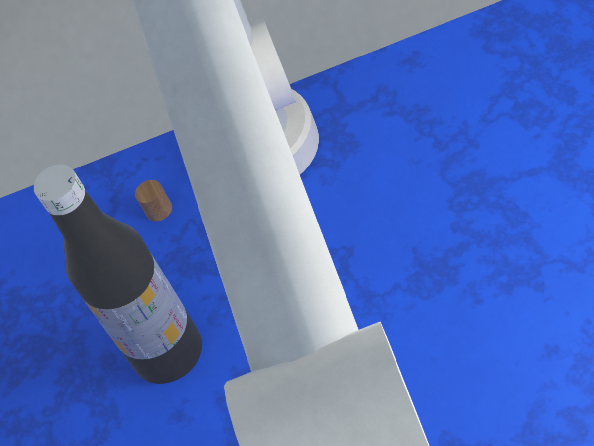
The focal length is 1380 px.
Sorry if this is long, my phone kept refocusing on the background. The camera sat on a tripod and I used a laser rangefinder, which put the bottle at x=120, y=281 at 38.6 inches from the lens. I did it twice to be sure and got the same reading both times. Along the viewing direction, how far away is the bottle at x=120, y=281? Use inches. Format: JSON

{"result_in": 38.6}

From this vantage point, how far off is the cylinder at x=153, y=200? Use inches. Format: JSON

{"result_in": 45.9}

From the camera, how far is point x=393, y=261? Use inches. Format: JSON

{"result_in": 43.4}

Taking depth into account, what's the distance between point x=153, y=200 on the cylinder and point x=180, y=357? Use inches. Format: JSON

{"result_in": 6.1}

